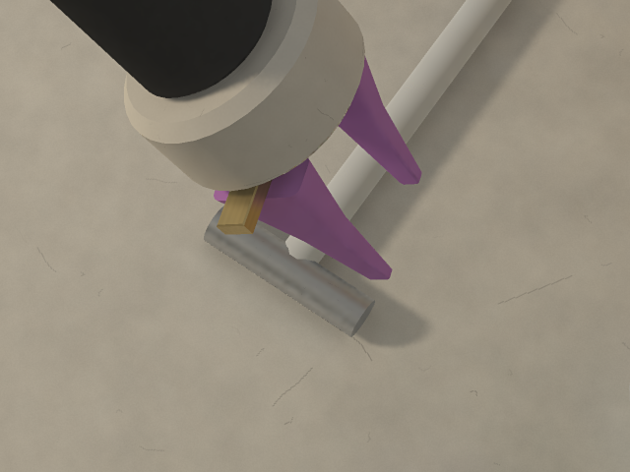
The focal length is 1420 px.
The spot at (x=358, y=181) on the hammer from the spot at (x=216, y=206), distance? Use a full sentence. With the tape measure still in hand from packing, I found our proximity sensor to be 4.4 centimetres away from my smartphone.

The direct distance between the spot at (x=358, y=181) on the hammer and the spot at (x=216, y=206) works out to 9.3 centimetres.

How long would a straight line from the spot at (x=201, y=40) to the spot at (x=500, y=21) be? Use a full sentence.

Going straight from the spot at (x=201, y=40) to the spot at (x=500, y=21) covers 57.3 centimetres.

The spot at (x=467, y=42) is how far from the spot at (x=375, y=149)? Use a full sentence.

The 3D distance between the spot at (x=375, y=149) and the spot at (x=467, y=42) comes to 42.5 centimetres.

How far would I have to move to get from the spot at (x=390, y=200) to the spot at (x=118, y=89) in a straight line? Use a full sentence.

The spot at (x=390, y=200) and the spot at (x=118, y=89) are 19.3 centimetres apart.

